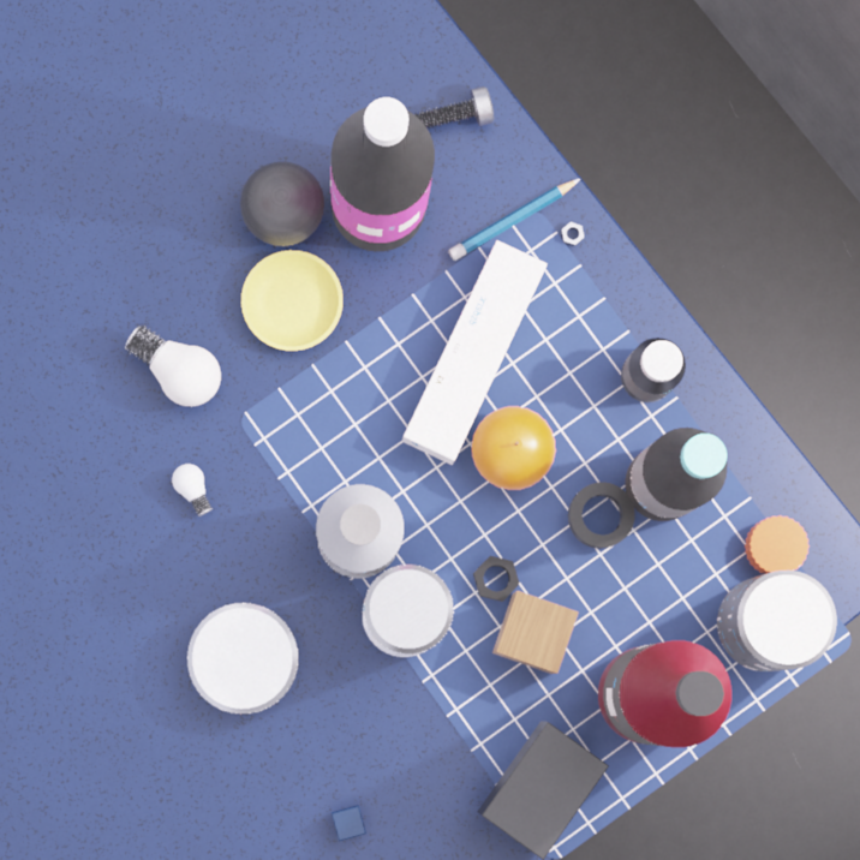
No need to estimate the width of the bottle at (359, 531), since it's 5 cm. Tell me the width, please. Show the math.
Actual size ~ 5.0 cm (given)
Answer: 5.0 cm
